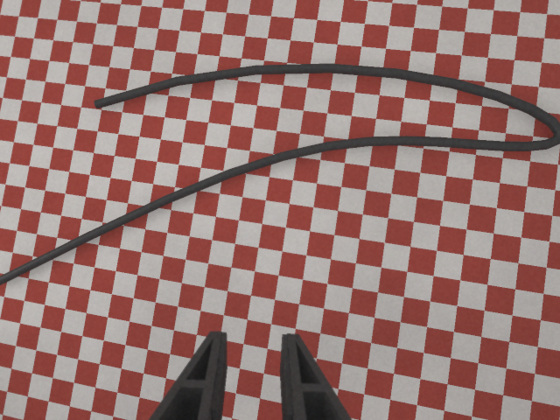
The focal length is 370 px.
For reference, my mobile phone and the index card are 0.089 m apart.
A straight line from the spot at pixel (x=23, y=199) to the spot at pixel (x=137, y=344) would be 0.098 m long.
